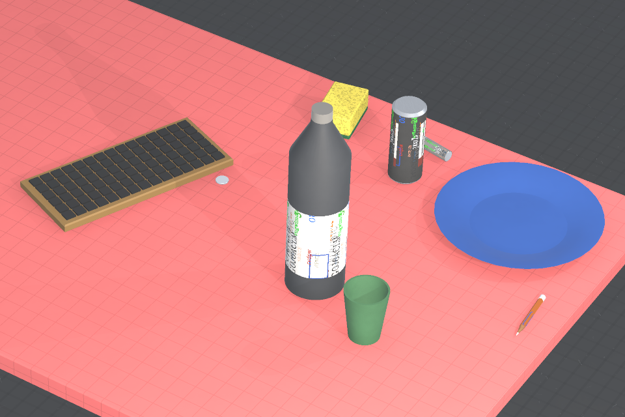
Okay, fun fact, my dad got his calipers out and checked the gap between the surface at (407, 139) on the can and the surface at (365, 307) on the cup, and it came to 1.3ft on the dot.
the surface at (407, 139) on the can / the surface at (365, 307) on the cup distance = 1.3ft
